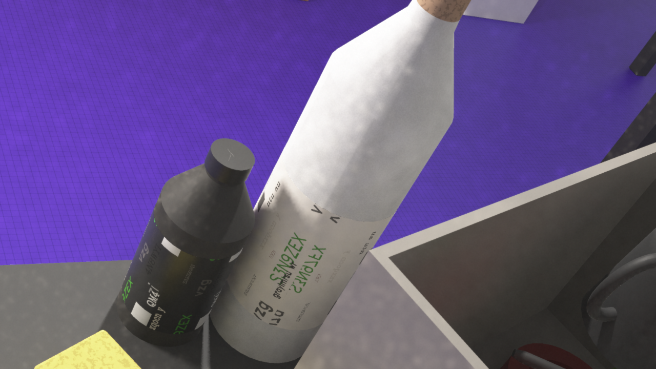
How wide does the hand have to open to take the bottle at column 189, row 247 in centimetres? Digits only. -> 6.4
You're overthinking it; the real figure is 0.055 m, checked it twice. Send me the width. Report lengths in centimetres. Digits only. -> 5.5
